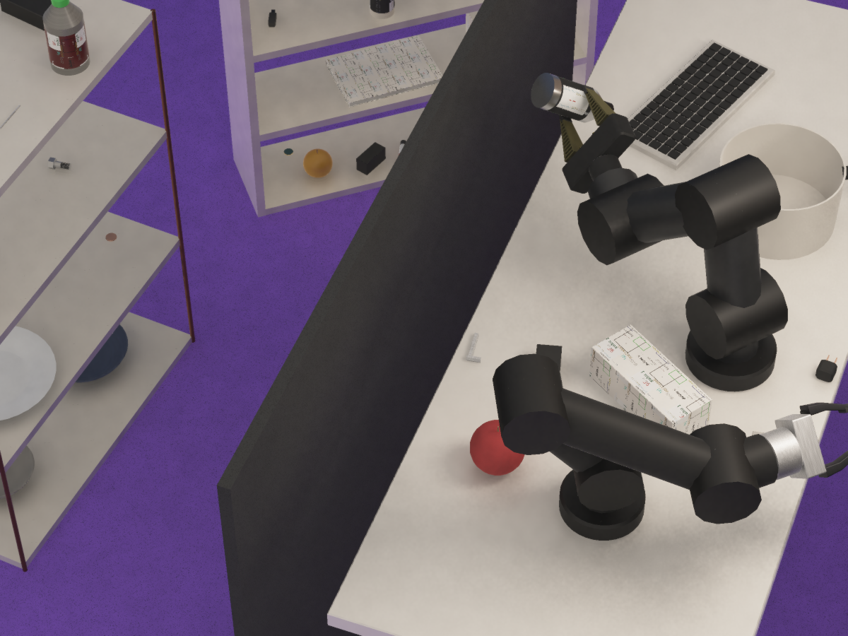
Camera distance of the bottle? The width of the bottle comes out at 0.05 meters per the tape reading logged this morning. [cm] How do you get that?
Physical size = 5.0 cm (given)
Opposite edges: (559, 114), (570, 80)
Apparent size = √((570 − 559)² + (114 − 80)²) = 36 px
Focal length ≈ 2270 px
Depth = focal length × physical size ÷ apparent size = 2270 × 5.0 ÷ 36 = 315.3 cm
